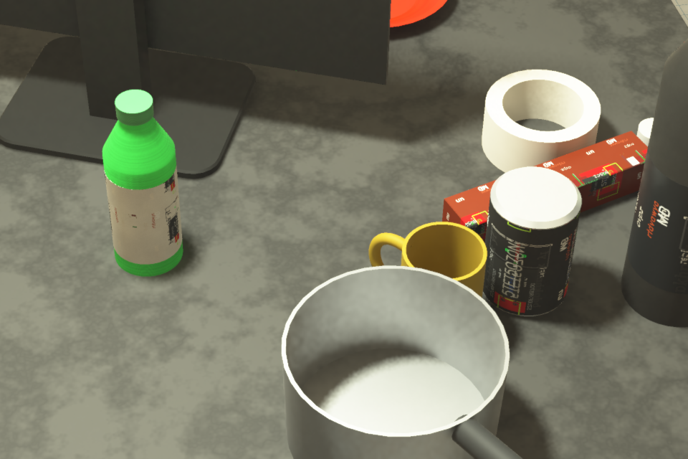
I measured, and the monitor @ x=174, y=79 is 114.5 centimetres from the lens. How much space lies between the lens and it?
114.5 centimetres.
